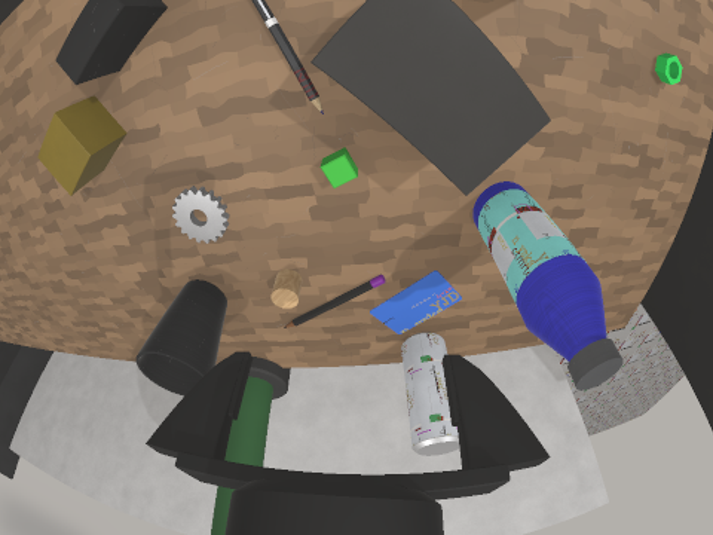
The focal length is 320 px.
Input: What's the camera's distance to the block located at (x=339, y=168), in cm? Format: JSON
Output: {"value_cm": 21.4}
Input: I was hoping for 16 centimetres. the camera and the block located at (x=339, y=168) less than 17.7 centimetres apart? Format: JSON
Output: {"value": false}
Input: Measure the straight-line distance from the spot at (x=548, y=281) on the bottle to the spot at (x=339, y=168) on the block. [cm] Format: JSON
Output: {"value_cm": 15.3}
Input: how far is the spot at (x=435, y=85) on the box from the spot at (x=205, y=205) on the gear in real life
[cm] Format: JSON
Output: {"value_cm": 20.1}
